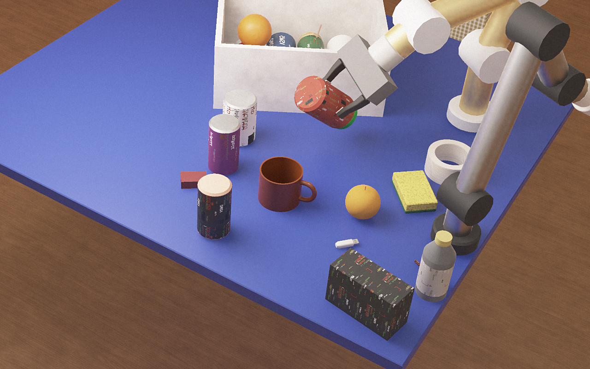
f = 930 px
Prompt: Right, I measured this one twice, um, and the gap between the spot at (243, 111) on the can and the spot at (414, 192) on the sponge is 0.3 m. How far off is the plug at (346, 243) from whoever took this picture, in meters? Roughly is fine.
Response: approximately 1.4 m

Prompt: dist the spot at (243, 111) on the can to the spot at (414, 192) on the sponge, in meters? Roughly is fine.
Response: 0.3 m

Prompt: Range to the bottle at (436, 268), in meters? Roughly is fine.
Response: approximately 1.3 m

